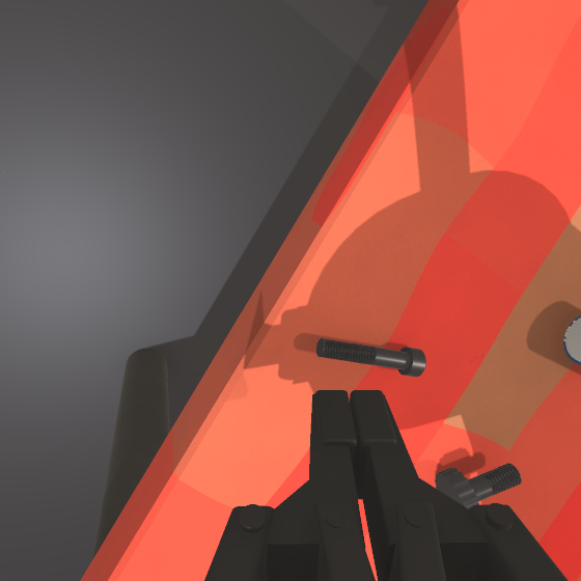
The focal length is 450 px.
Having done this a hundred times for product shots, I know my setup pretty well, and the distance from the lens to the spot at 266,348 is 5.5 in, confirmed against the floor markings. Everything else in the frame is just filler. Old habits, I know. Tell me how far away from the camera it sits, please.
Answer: You said it's 5.5 in.
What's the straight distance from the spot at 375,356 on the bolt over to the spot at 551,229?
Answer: Straight line: 3.1 in.
